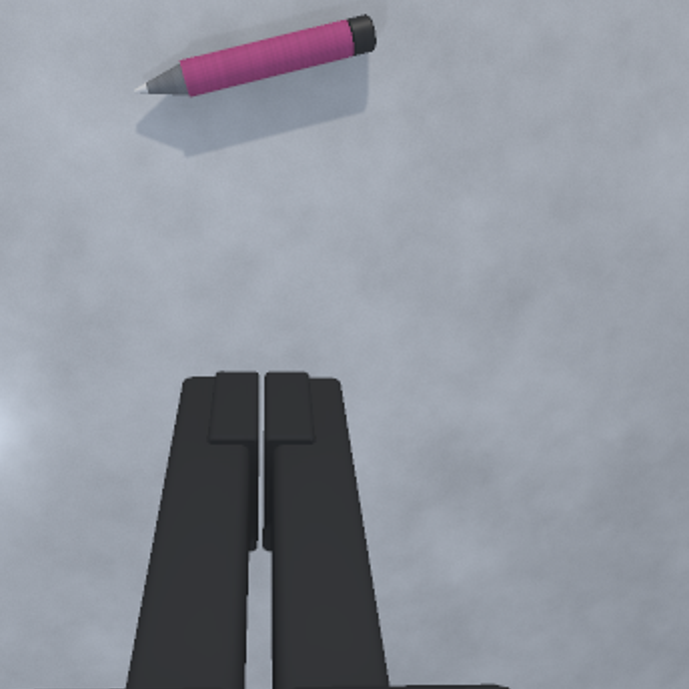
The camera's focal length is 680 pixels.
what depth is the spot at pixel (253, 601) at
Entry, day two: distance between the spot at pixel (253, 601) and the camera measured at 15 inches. 15 inches
